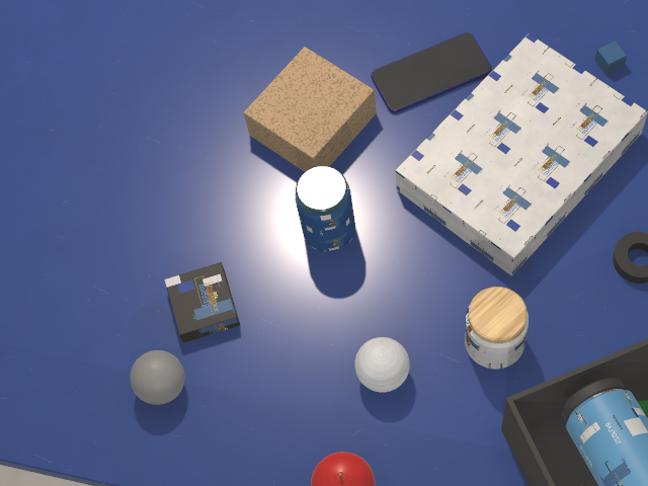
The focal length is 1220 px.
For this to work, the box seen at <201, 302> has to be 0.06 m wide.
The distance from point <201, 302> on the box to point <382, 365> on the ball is 0.25 m.
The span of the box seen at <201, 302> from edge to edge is 0.08 m.
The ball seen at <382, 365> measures 0.07 m across.
